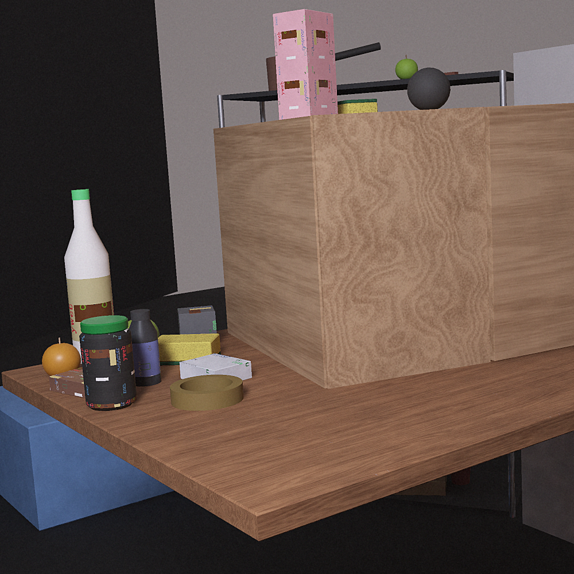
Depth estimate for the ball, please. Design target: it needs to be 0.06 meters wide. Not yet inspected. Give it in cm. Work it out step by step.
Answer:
Physical size ≈ 6.5 cm
Edges: (407, 88), (450, 88)
Size in the image = 450 - 407 = 43 px
Focal length ≈ 900 px
Depth = focal length * physical size / size in the image = 900 * 6.5 / 43 = 136.0 cm
